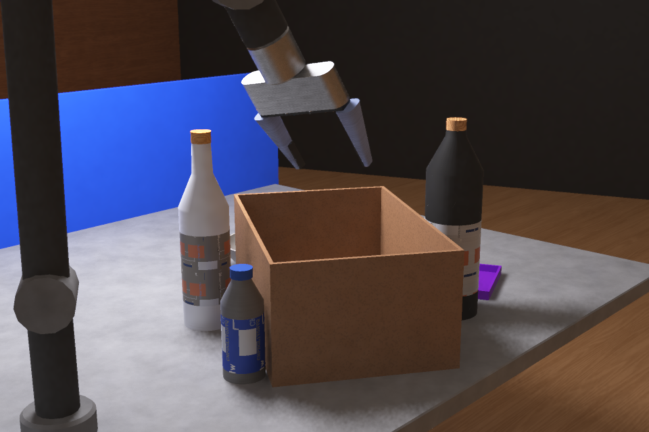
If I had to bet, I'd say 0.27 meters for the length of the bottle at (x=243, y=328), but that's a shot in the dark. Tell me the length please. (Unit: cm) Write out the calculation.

Depth ≈ 114.4 cm
Edges: (241, 264), (244, 383)
Size in pixels = √((244 − 241)² + (383 − 264)²) = 119 px
Focal length ≈ 870 px
True size = depth × size in pixels ÷ focal length = 114.4 × 119 ÷ 870 = 15.6 cm
